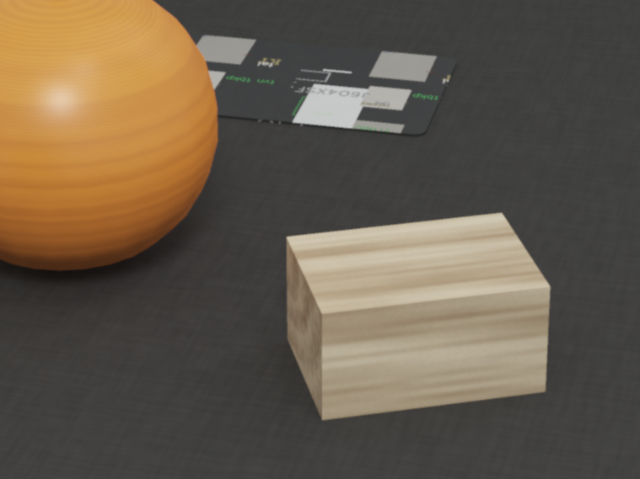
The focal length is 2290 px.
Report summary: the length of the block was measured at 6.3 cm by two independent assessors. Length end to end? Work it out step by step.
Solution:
Physical size ~ 6.3 cm (as stated)
Answer: 6.3 cm
